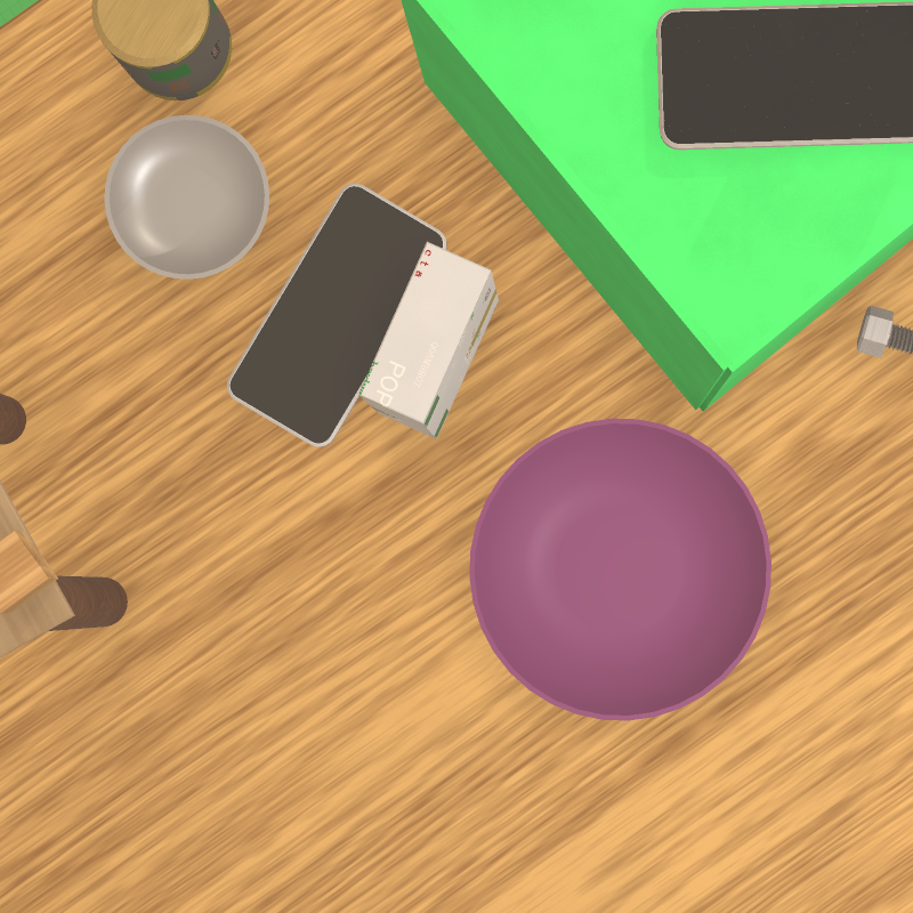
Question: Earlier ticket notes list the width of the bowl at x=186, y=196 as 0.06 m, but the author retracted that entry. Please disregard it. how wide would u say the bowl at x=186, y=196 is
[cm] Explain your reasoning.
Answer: Distance ~ 174.1 cm
Edges: (105, 197), (268, 197)
Size in the image = 268 - 105 = 163 px
Focal length ~ 2910 px
True size = distance * size in the image / focal length = 174.1 * 163 / 2910 = 9.8 cm
